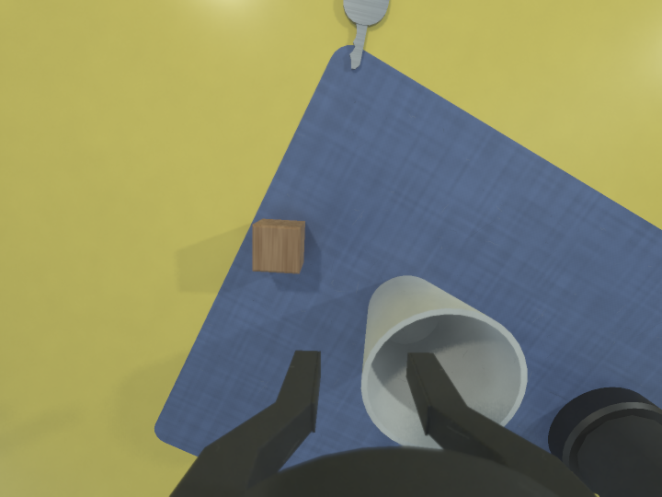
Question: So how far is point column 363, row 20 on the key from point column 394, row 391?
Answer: About 231mm apart.

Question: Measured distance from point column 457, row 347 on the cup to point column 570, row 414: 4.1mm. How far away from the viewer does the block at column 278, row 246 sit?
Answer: 194mm or so.

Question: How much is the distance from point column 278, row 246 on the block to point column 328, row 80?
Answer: My estimate is 113mm.

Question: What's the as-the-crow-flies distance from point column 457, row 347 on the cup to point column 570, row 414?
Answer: Roughly 133mm. The 4.1mm figure must have the wrong number or unit.

